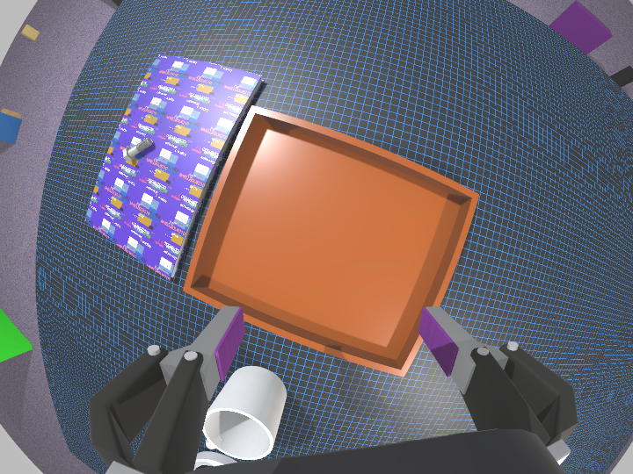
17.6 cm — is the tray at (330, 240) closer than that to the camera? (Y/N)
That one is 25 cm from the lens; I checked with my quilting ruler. N
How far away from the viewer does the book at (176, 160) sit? Around 24.8 cm
